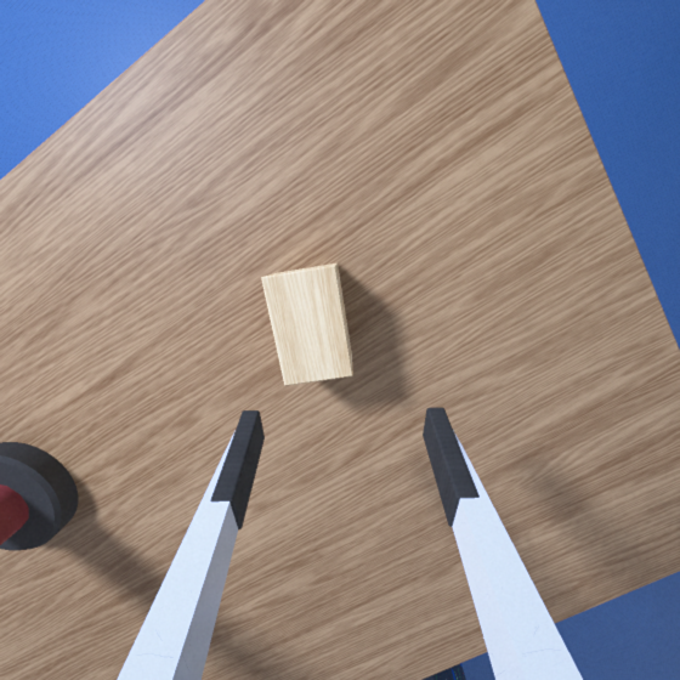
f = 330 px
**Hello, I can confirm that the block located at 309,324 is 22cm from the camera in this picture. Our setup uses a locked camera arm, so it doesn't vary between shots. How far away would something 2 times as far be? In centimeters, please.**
44

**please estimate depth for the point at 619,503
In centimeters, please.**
31.3

